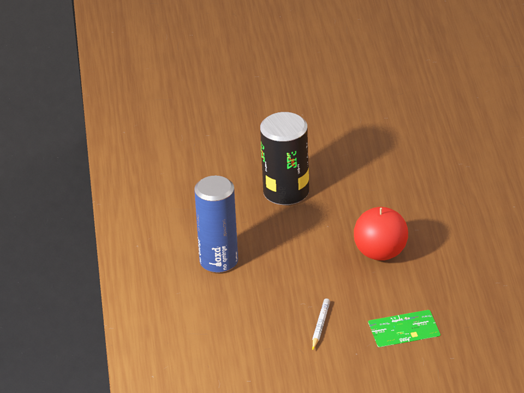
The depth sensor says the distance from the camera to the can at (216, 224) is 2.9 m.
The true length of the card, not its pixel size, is 0.08 m.
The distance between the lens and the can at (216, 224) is 2.9 m.
